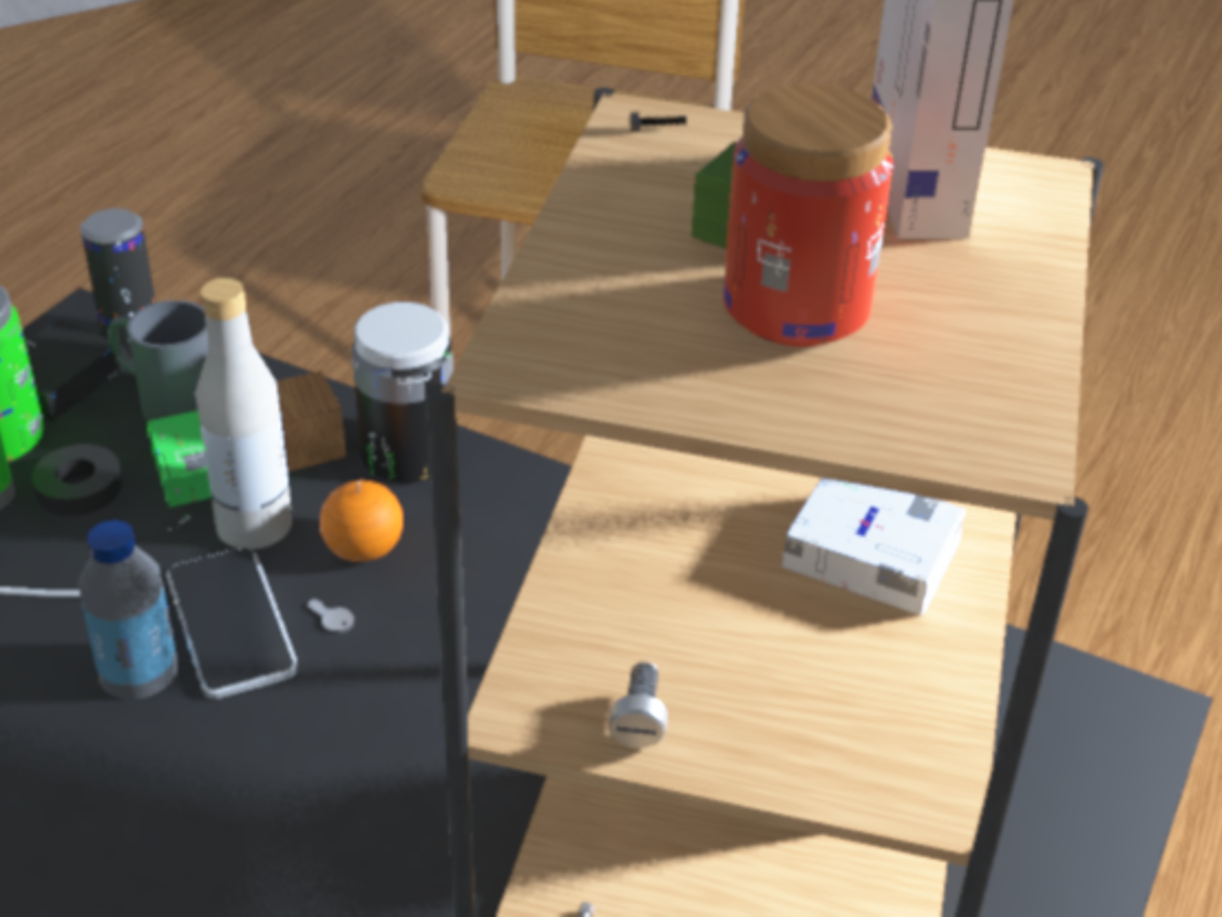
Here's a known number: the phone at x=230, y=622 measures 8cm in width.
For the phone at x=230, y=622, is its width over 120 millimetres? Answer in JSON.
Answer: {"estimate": false}
